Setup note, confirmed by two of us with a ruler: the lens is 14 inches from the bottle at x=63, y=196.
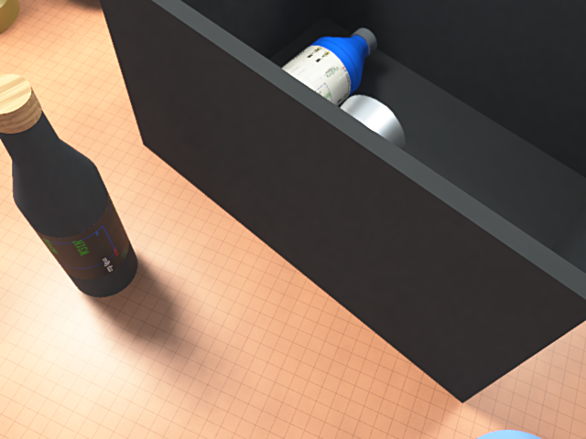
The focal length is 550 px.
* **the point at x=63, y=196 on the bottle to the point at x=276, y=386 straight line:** 9 inches
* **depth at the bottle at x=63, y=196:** 14 inches
